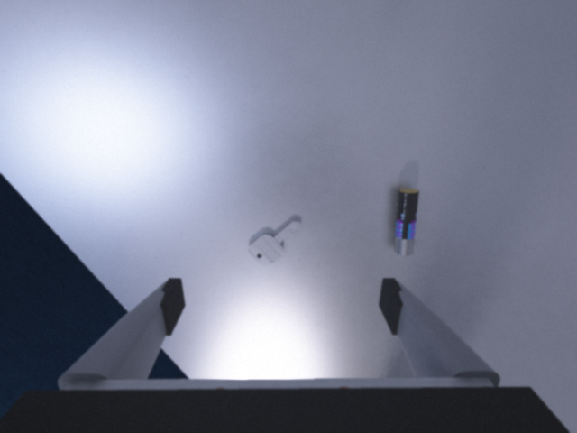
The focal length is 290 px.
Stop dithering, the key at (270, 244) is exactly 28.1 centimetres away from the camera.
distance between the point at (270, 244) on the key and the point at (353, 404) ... 19.7 centimetres
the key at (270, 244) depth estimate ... 28.1 centimetres
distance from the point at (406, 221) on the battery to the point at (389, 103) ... 10.3 centimetres
